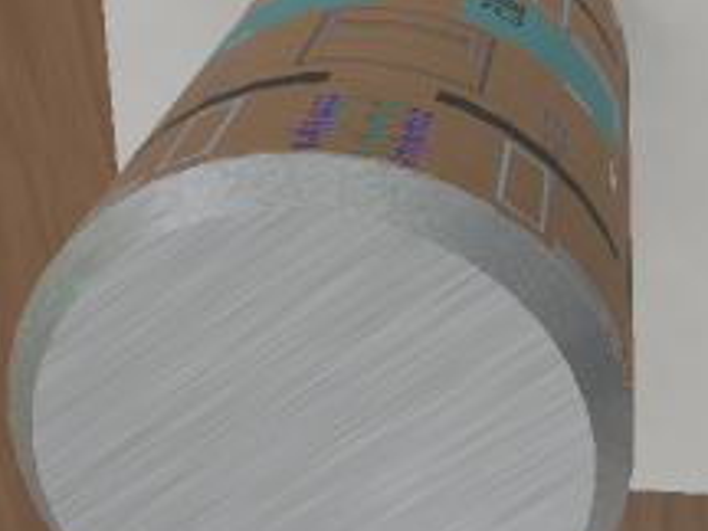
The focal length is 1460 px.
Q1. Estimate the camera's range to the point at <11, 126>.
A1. Roughly 11 in.

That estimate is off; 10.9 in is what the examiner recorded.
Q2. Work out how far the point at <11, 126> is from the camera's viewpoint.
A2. Depth: 10.9 in.

